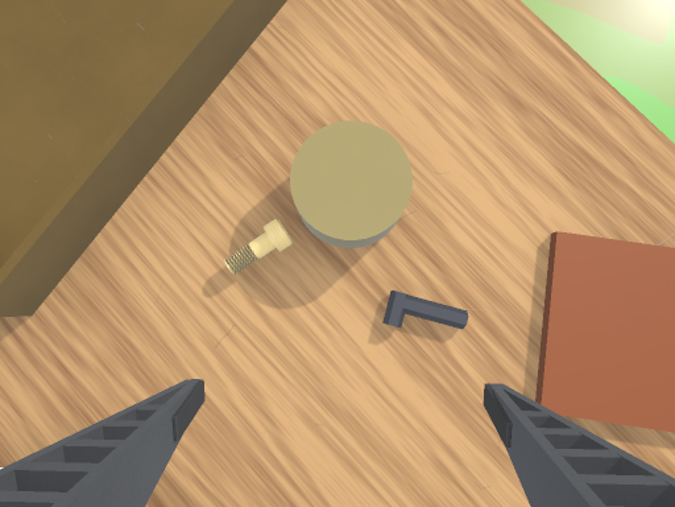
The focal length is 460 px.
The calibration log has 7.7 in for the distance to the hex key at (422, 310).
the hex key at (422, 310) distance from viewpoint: 7.7 in
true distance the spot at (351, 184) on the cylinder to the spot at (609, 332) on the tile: 4.9 in
